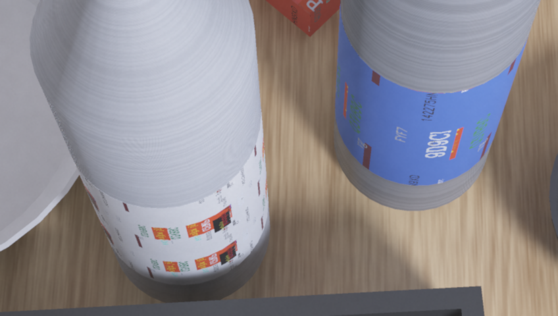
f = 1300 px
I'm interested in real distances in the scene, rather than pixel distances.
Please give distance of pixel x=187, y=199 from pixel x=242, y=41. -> Around 9.1 cm
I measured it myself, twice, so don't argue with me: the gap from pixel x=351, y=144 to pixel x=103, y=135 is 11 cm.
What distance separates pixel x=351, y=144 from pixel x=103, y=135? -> 11 cm
